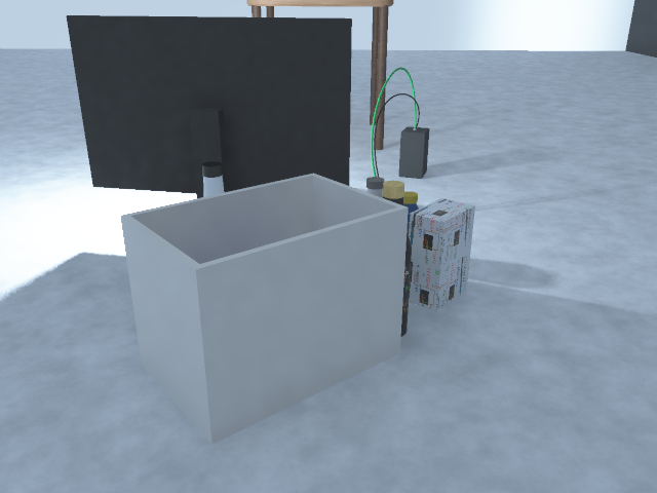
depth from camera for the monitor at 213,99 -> ~1082 millimetres
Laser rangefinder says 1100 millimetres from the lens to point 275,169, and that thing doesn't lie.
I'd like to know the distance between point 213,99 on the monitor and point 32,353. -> ~514 millimetres
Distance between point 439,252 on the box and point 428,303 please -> ~94 millimetres
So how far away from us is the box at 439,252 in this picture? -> ~923 millimetres
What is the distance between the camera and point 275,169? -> 1100 millimetres
